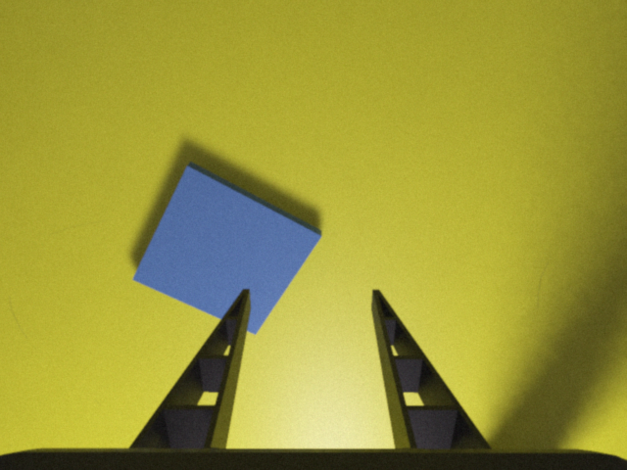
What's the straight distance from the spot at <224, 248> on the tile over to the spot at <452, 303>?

Looks like 143 millimetres.

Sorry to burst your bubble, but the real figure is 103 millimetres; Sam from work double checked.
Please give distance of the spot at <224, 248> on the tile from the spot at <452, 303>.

No need to estimate: it's 103 millimetres.

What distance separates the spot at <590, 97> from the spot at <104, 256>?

199 millimetres

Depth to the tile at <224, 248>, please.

The camera is 188 millimetres from the tile at <224, 248>.

